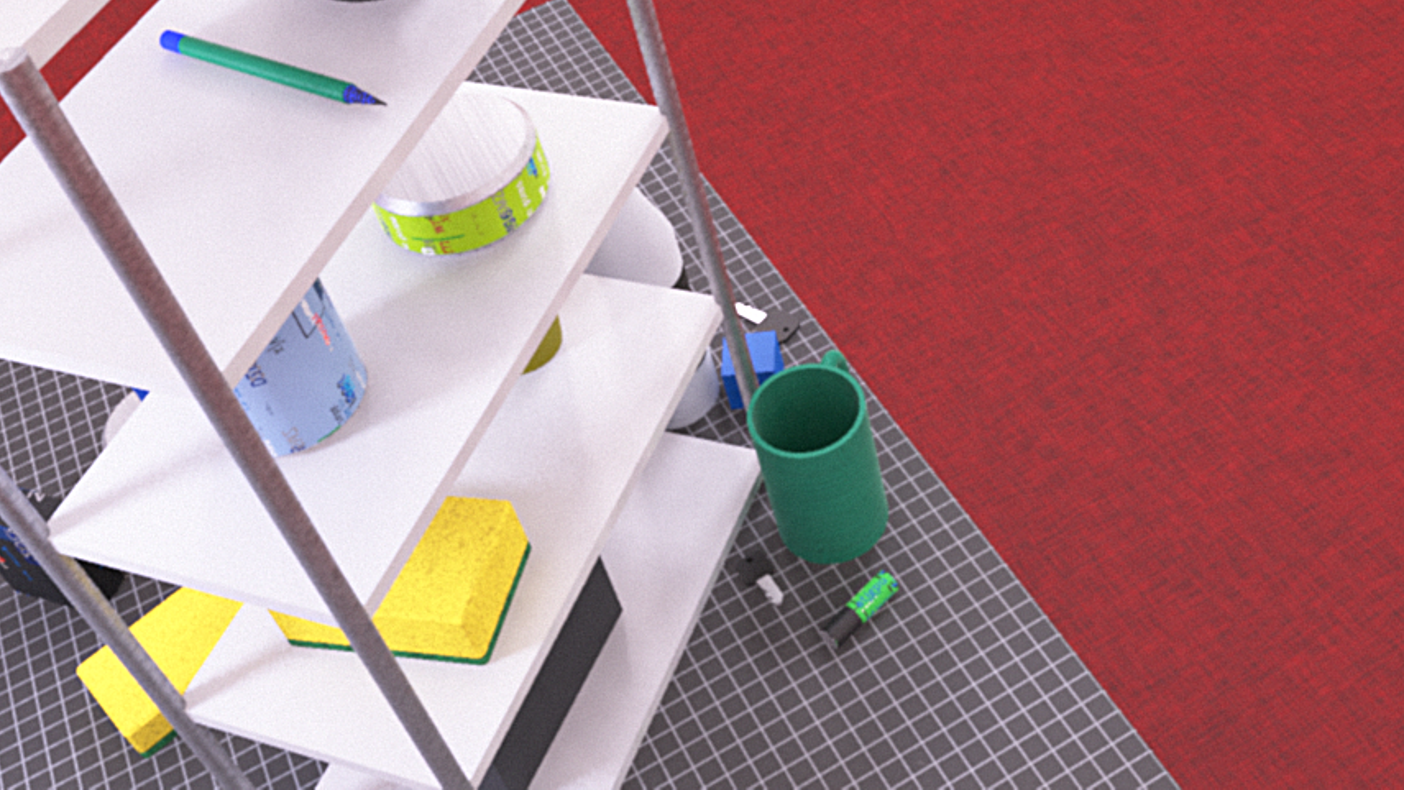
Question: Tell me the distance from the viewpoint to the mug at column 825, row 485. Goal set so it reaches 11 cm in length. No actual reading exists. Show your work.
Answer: Physical span ≈ 11.6 cm
Edge pixels: (793, 367), (849, 559)
Span in the image = √((849 − 793)² + (559 − 367)²) = 200 px
Focal length ≈ 1700 px
Distance from the camera = focal length × physical span ÷ span in the image = 1700 × 11.6 ÷ 200 = 98.6 cm
